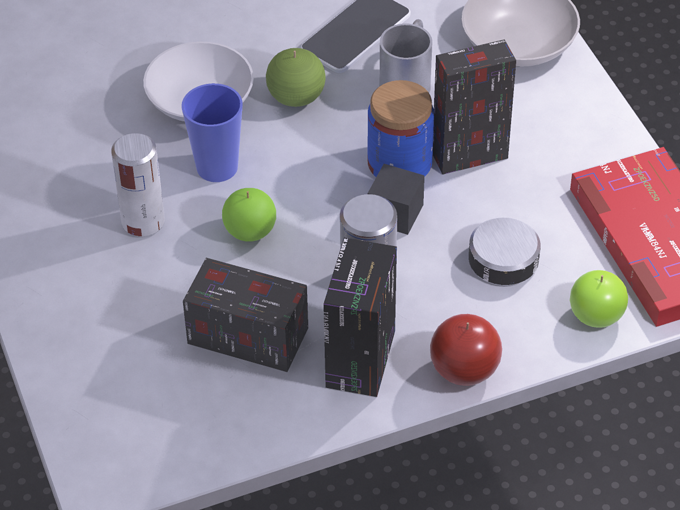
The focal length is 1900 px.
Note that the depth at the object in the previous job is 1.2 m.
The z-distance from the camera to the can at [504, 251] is 2.3 m.
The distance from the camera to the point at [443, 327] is 2.1 m.
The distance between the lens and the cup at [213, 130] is 2.3 m.
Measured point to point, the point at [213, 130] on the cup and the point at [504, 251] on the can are 0.4 m apart.
